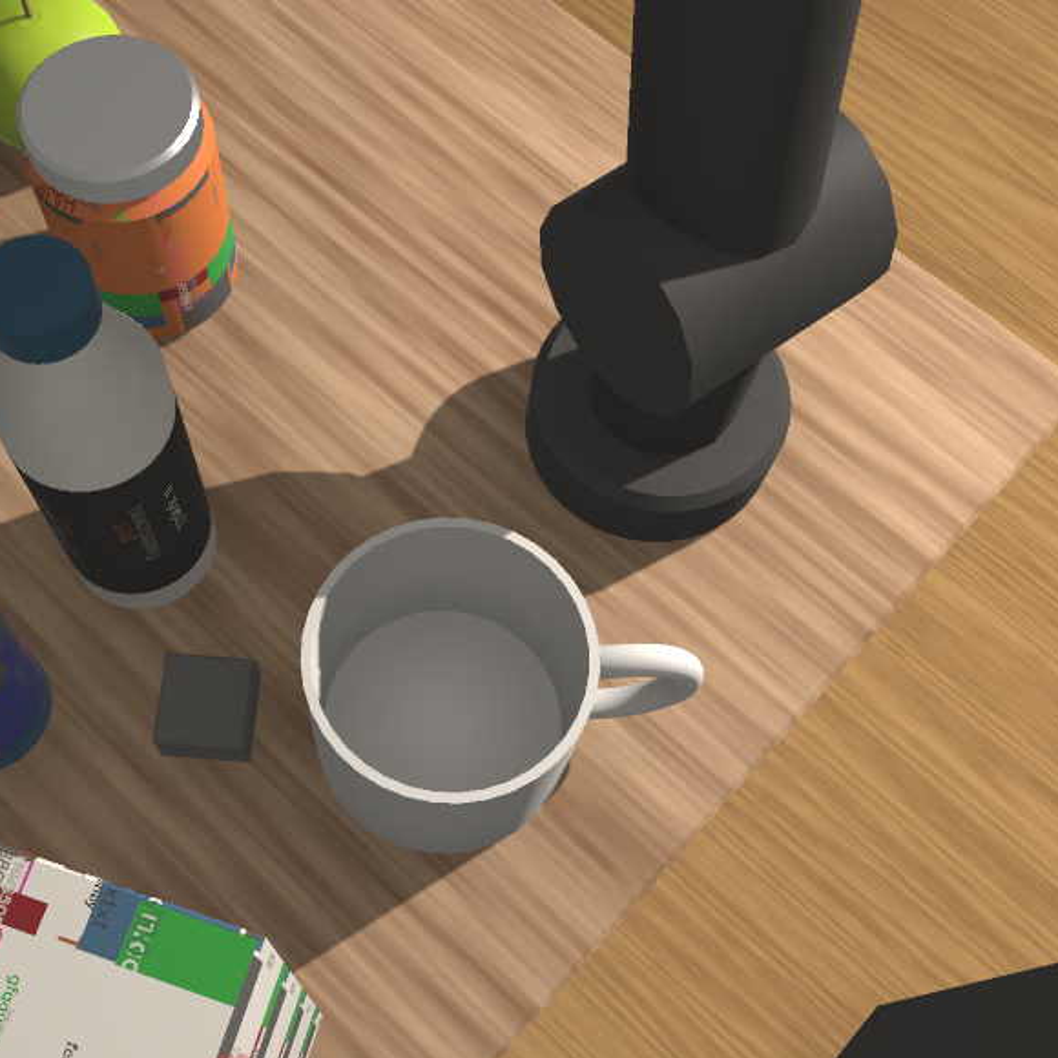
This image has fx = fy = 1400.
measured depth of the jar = 0.444 m.
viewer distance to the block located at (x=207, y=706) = 0.457 m.
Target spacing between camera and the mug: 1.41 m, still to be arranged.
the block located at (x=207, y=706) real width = 0.032 m.
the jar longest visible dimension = 0.109 m.
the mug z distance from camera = 0.478 m.
